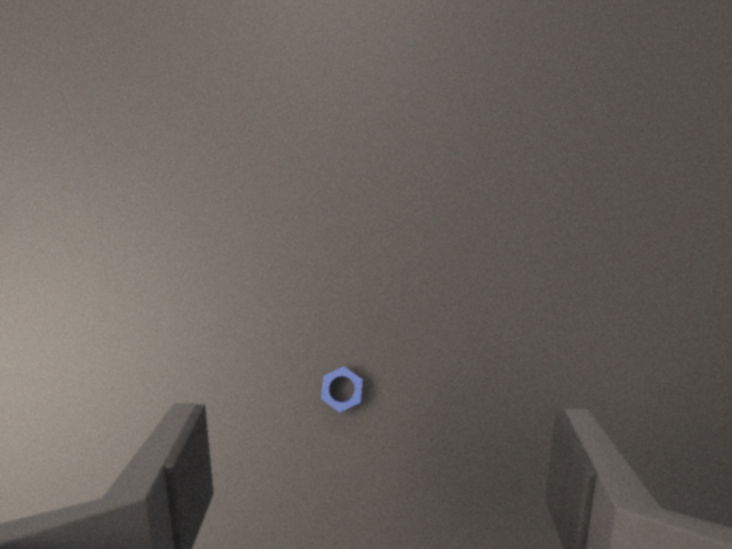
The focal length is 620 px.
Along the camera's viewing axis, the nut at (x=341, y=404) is 20 centimeters out.
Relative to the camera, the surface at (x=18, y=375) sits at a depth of 21 centimeters.
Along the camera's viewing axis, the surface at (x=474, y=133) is 23 centimeters out.
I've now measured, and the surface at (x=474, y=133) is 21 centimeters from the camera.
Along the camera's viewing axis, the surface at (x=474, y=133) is 21 centimeters out.
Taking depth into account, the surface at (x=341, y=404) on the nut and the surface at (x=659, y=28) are 17 centimeters apart.
